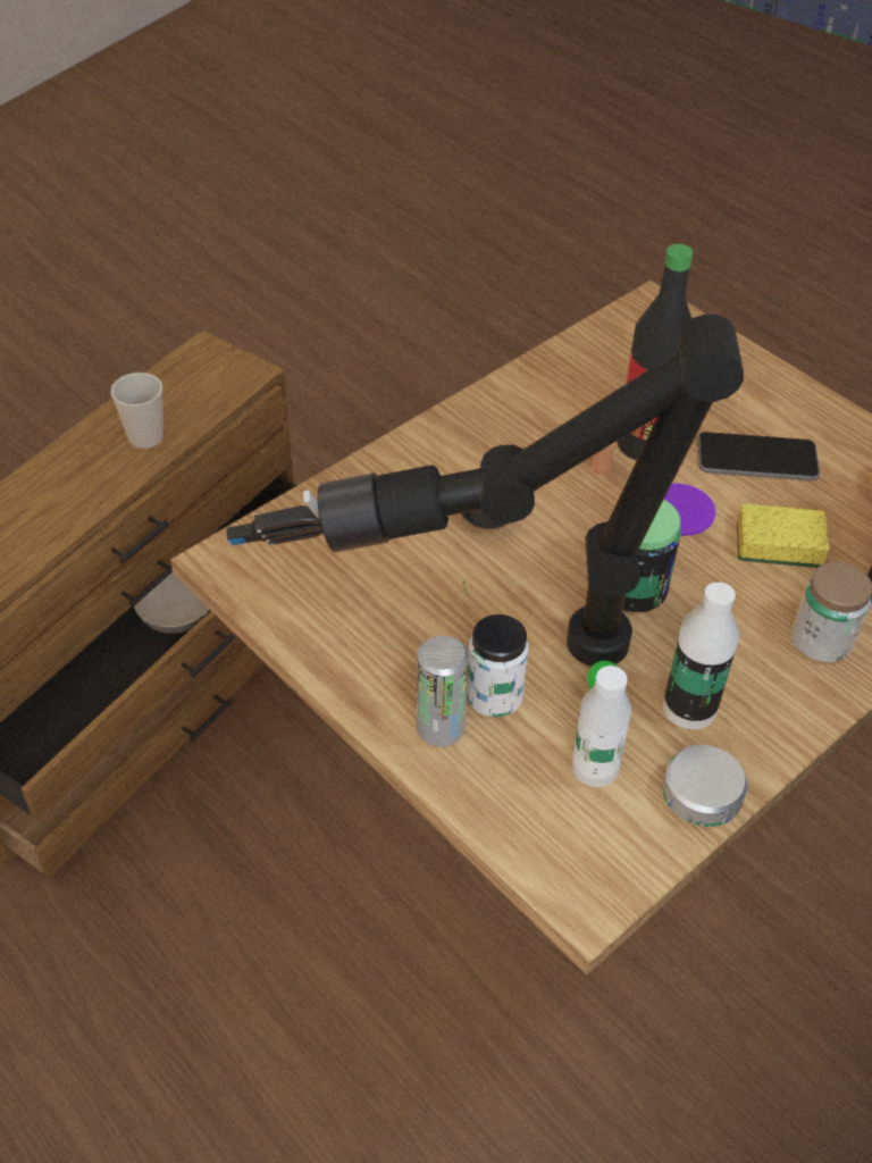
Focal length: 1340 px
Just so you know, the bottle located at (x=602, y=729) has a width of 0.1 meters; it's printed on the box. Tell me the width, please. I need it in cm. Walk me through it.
Real span ≈ 10.0 cm (as stated)
Answer: 10.0 cm
